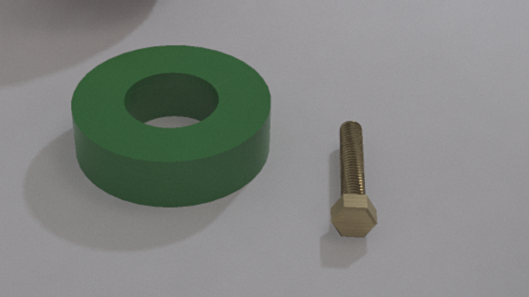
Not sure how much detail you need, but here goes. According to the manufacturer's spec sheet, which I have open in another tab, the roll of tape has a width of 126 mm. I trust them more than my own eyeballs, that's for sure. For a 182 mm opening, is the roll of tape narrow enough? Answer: yes
